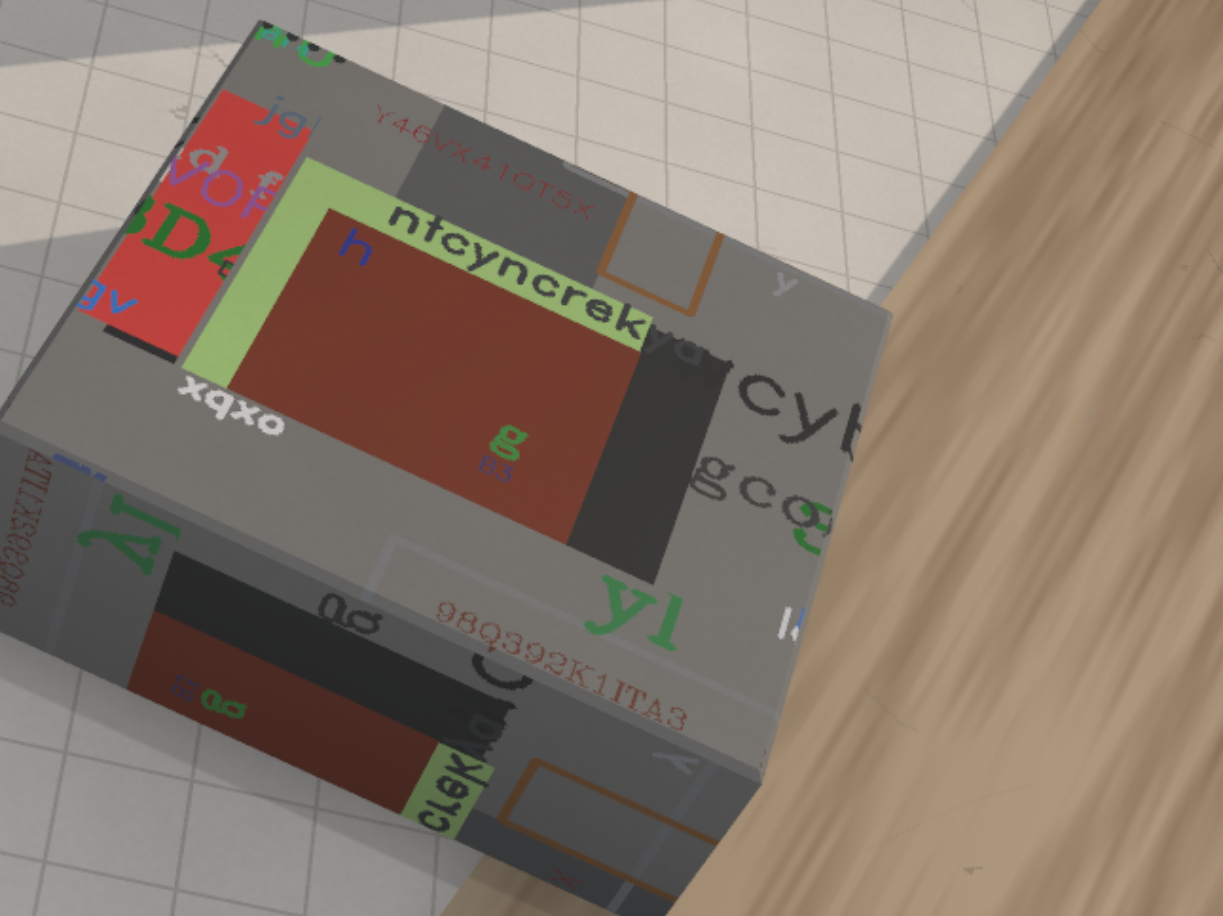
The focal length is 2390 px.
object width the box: 7.7 centimetres.
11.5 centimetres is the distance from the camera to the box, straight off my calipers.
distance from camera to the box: 11.5 centimetres.
